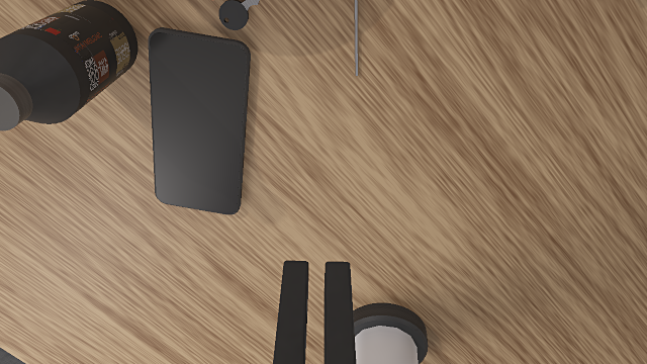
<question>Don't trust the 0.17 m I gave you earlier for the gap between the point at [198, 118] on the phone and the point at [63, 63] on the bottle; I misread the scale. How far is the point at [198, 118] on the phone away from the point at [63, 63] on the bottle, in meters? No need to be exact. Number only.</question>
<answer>0.12</answer>
